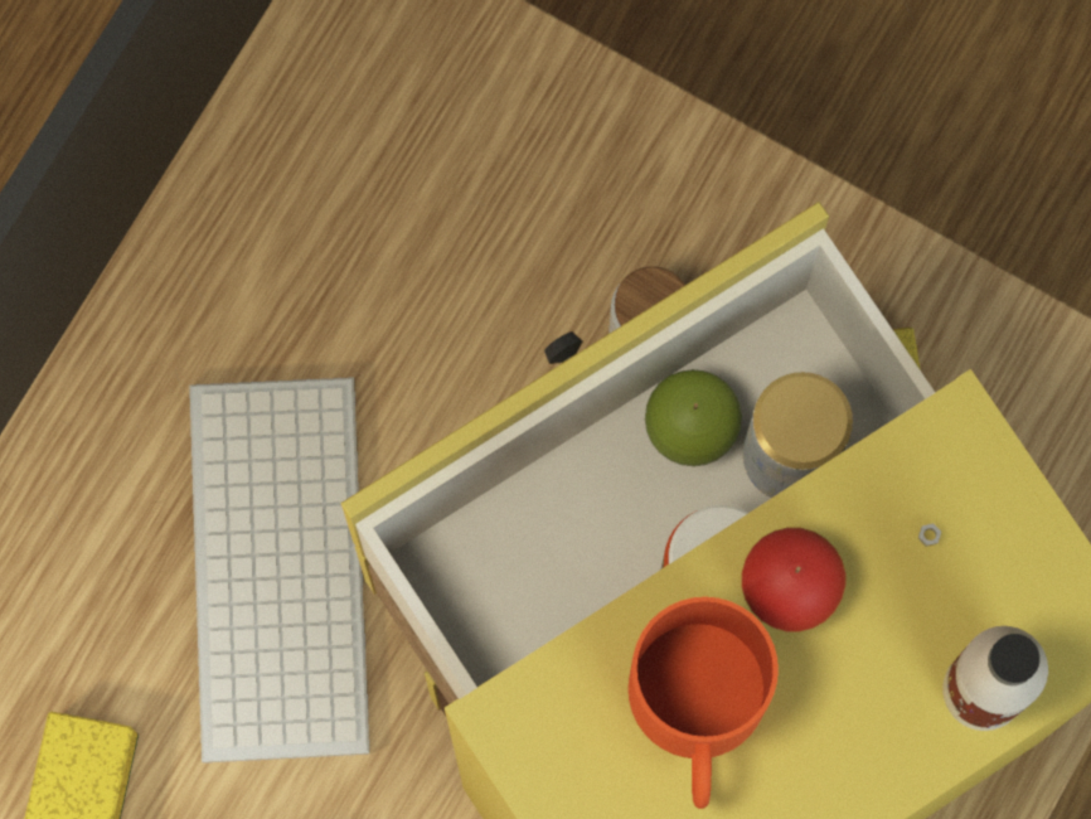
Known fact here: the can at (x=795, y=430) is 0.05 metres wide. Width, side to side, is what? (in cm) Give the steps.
Actual span ≈ 5.0 cm (your figure)
No estimate is needed, so the answer is 5.0 cm.
